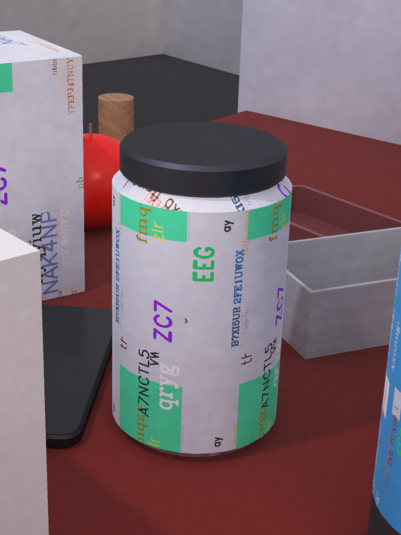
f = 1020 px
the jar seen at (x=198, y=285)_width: 9cm
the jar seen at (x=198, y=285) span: 17cm
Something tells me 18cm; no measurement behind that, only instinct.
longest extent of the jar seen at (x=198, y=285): 17cm
